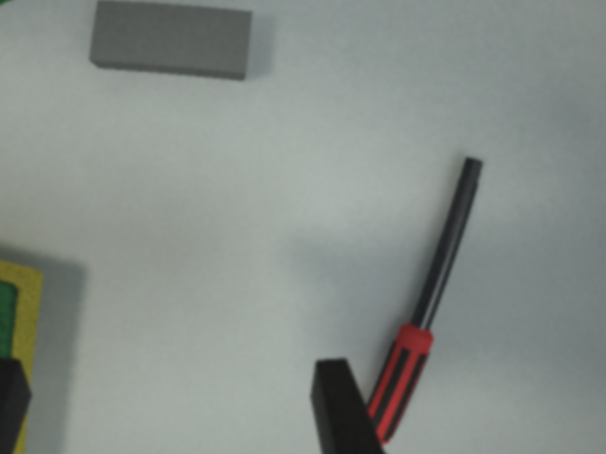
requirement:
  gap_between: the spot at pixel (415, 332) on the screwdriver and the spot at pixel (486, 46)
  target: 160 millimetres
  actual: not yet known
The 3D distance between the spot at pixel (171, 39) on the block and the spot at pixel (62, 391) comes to 170 millimetres.
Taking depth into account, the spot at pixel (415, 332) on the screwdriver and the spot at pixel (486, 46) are 140 millimetres apart.
